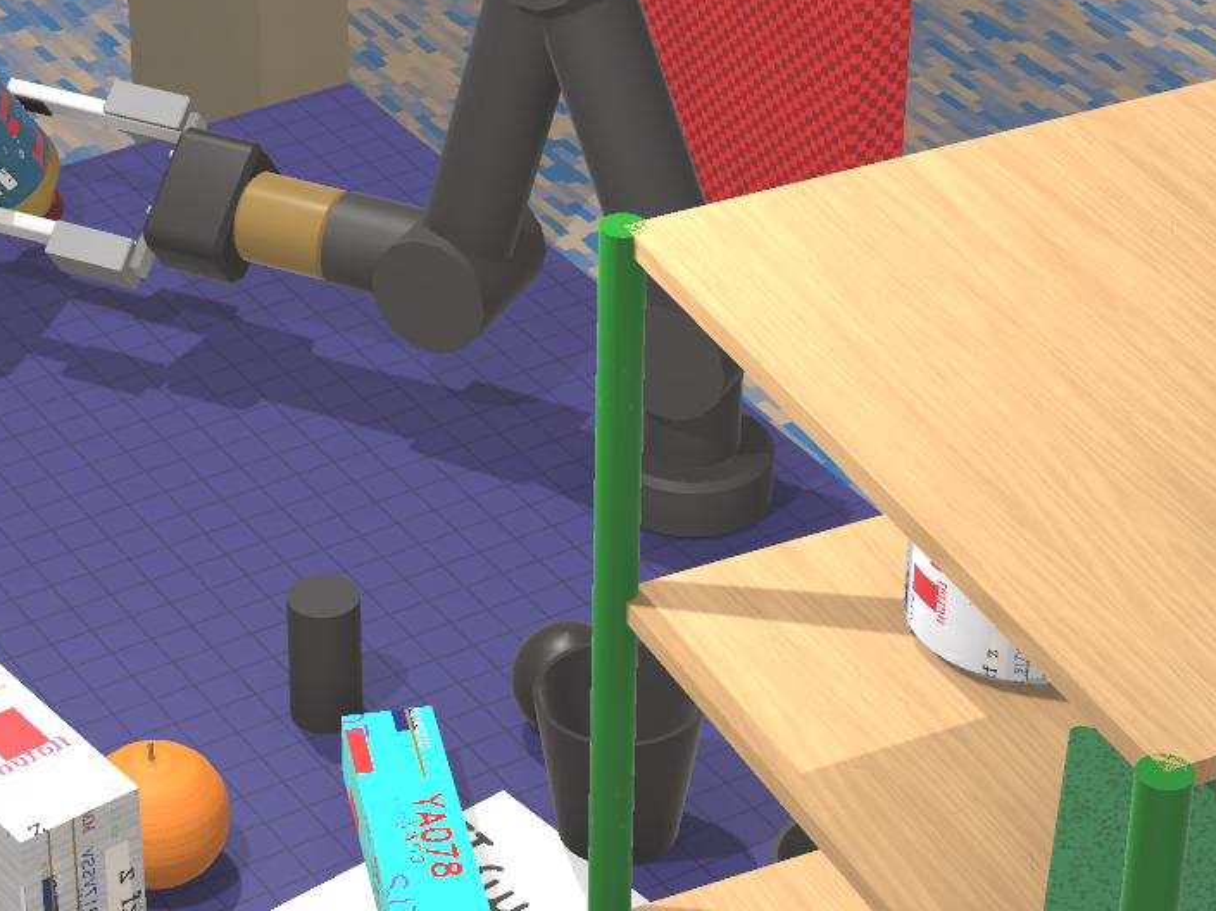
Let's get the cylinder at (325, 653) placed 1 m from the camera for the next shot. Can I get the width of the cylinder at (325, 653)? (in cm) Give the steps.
Distance from the camera: about 192.4 cm
Edge pixels: (288, 655), (360, 653)
Span in pixels = sqrt((360 - 288)^2 + (655 - 653)^2) = 72 px
Focal length: about 4010 px
Actual span = distance from the camera * span in pixels / focal length = 192.4 * 72 / 4010 = 3.5 cm
